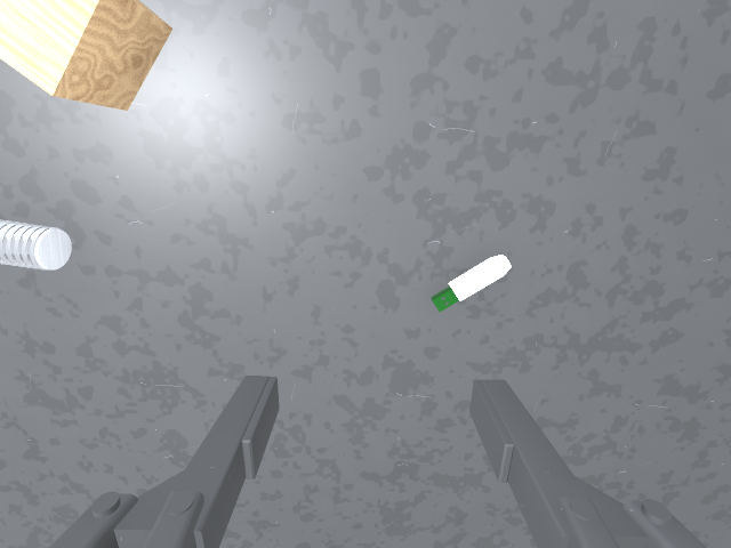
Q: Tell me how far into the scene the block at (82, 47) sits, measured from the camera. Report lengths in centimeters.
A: approximately 11.5 centimeters
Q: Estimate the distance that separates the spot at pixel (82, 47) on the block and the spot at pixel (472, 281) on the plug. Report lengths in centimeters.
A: approximately 18 centimeters
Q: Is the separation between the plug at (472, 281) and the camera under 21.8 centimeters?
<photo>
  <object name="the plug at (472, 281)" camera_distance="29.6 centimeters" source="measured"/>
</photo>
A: no
